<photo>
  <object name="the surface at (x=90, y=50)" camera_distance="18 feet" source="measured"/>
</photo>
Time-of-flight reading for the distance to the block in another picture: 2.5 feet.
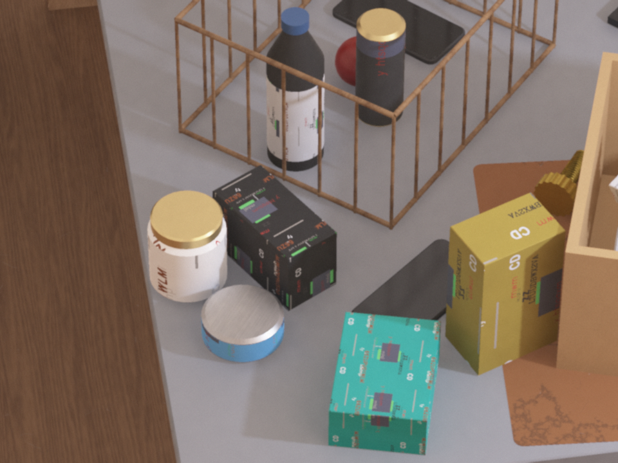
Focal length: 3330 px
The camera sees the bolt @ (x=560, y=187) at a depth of 13 feet.
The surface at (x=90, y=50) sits 18 feet from the camera.
